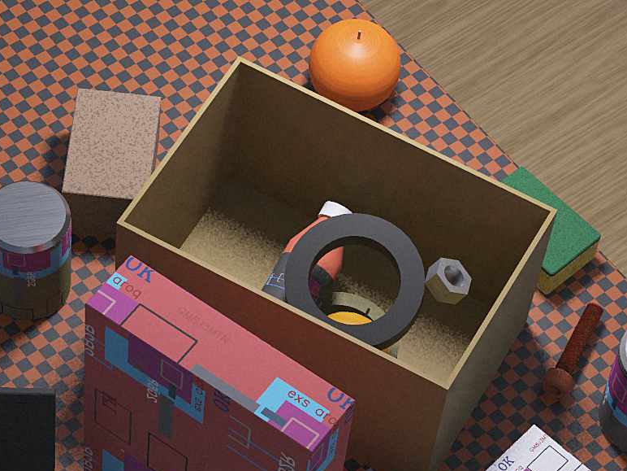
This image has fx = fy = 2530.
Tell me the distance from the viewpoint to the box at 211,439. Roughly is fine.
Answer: roughly 6 feet
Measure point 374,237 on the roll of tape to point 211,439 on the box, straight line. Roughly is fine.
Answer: roughly 1 foot
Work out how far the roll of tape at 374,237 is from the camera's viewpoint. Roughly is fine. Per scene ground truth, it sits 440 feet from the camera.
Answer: Roughly 7 feet. The 440 feet figure must have the wrong number or unit.
